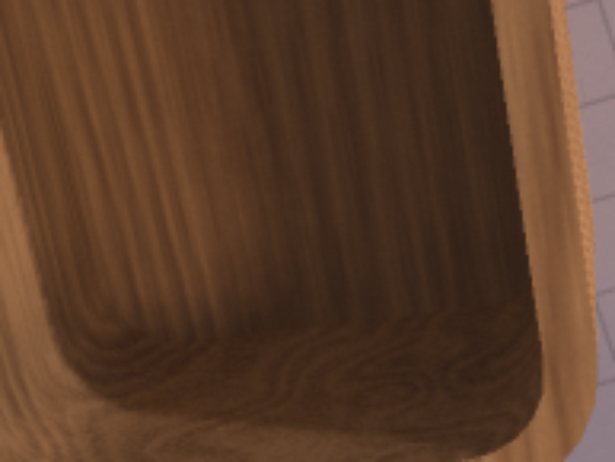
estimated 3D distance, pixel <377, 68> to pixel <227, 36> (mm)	24
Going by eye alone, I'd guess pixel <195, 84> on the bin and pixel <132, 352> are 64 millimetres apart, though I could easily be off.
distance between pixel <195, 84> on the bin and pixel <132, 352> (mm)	45
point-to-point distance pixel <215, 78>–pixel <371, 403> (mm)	59
